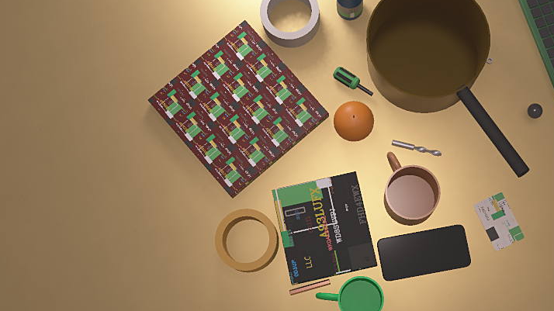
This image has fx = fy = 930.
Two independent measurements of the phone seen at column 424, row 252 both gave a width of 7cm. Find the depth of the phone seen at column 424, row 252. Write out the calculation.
Physical size: about 7.0 cm (your figure)
Edges: (419, 231), (427, 273)
Size in the image = sqrt((427 - 419)^2 + (273 - 231)^2) = 43 px
Depth = focal length * physical size / size in the image = 930 * 7.0 / 43 = 151.4 cm
